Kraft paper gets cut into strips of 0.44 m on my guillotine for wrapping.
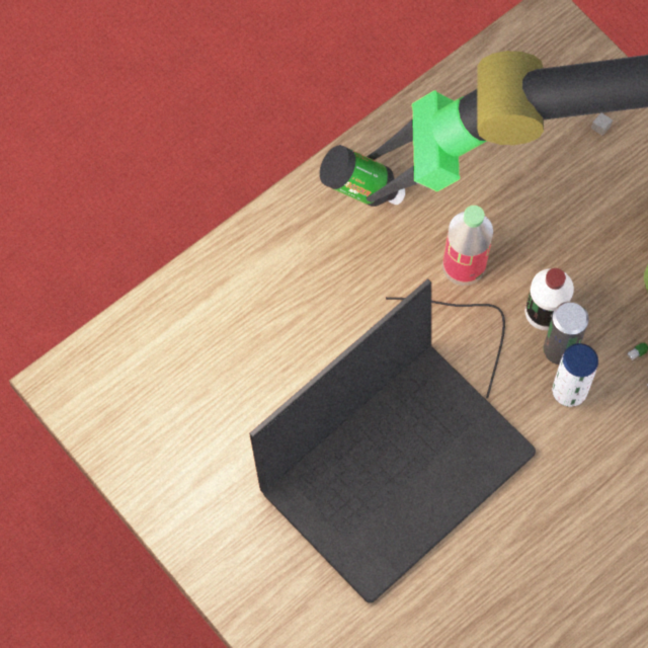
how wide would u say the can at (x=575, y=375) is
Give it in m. 0.05 m
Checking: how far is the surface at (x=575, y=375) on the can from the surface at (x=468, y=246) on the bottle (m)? 0.25 m
